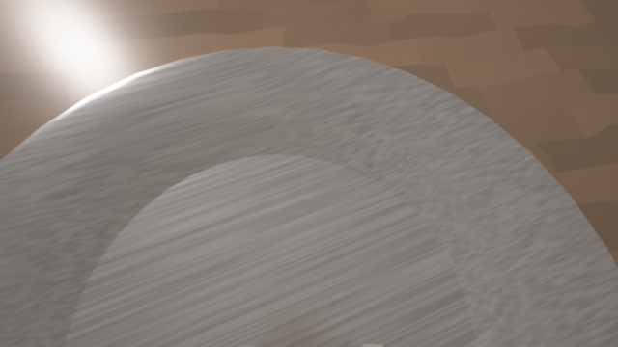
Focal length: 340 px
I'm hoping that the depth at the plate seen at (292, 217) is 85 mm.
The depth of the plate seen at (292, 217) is 128 mm.
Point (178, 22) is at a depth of 177 mm.
